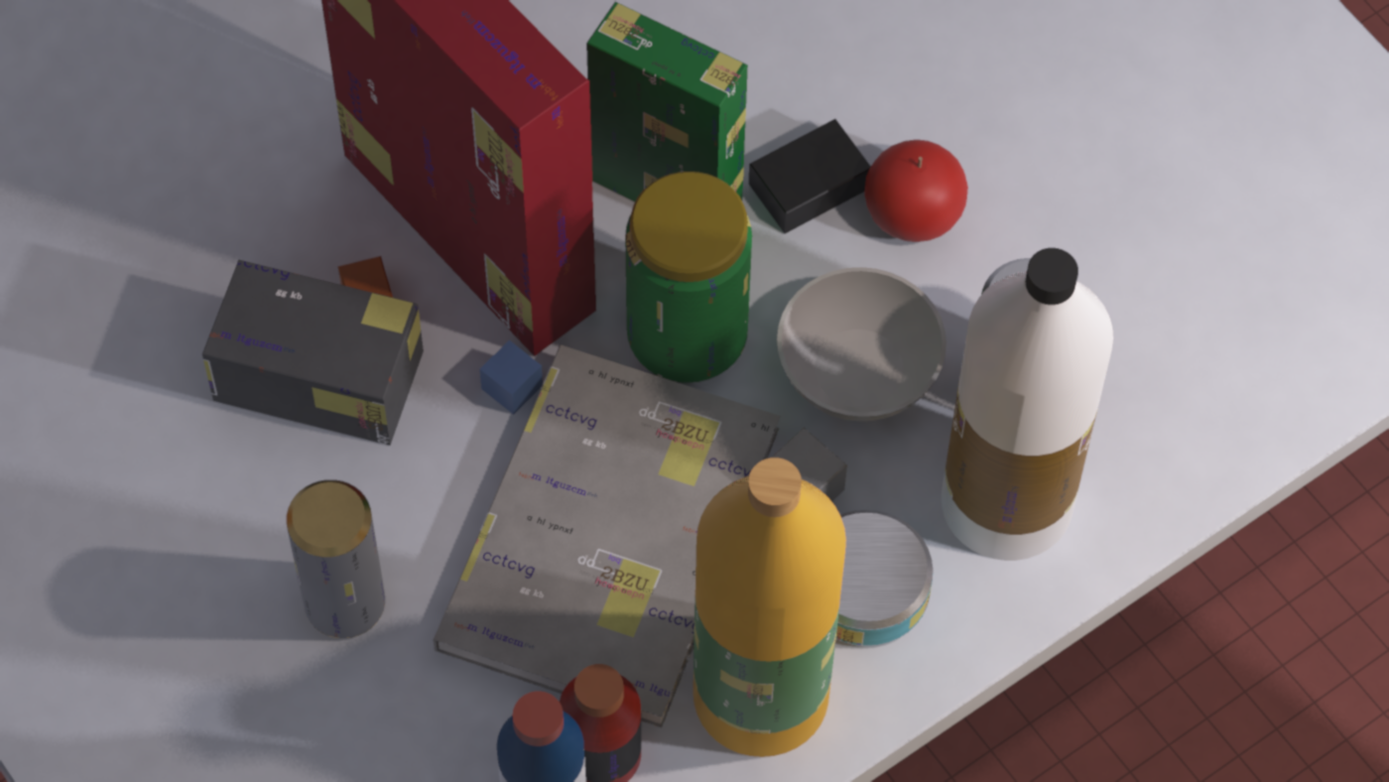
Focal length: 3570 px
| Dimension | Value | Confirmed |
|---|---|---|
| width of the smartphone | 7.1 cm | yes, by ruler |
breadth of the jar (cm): 8
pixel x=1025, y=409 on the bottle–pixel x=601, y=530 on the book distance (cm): 33
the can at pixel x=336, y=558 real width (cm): 5
